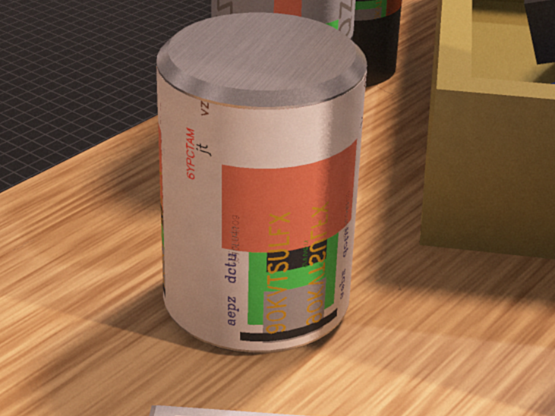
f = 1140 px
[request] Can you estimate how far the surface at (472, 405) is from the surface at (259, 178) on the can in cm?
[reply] 11.3 centimeters.
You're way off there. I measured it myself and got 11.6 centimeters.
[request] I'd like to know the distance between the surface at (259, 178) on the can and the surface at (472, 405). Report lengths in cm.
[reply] 11.6 centimeters.
